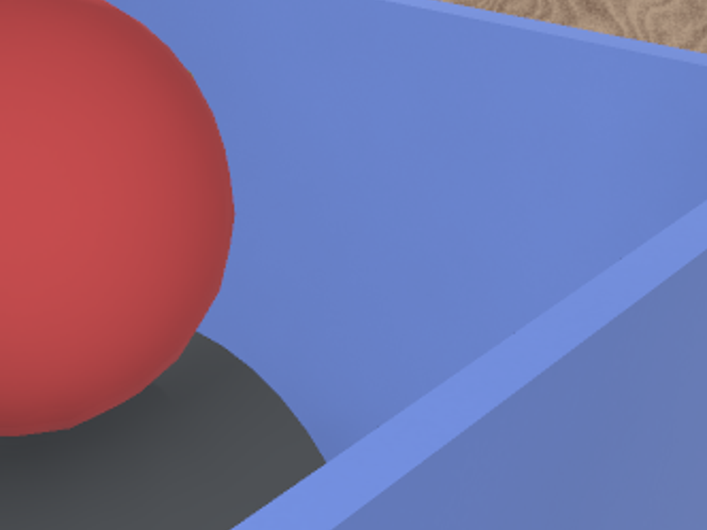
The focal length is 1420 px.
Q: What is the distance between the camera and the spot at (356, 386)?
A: 28.4 centimeters.
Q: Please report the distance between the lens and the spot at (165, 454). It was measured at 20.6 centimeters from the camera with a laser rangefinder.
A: 20.6 centimeters.
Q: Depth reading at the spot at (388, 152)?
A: 25.9 centimeters.
